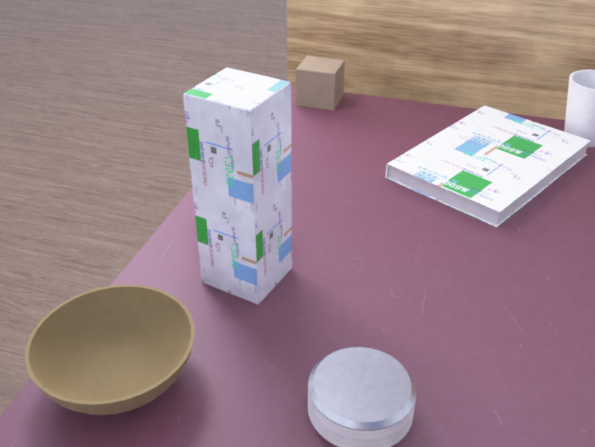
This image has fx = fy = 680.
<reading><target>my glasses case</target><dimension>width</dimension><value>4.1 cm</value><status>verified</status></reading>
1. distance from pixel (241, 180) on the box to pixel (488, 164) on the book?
About 38.5 cm.
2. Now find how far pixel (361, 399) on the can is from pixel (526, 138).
About 51.6 cm.
